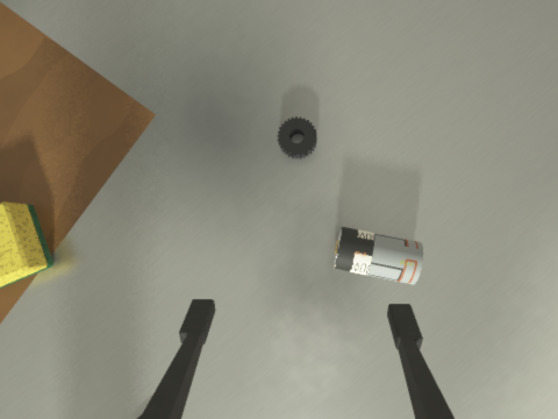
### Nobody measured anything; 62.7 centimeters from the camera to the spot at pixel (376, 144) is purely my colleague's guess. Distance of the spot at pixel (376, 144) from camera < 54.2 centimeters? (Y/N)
Y.

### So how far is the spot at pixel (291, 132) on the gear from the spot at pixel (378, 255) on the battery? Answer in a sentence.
That's roughly 11.9 centimeters.

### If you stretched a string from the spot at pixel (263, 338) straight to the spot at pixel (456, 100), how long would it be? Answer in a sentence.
My estimate is 25.2 centimeters.

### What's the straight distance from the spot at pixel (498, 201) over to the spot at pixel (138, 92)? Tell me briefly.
About 31.7 centimeters apart.

